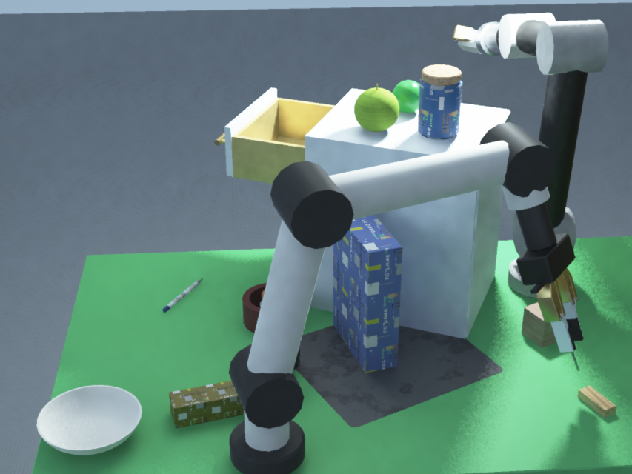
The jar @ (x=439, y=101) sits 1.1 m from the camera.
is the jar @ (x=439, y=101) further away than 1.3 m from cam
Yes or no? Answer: No
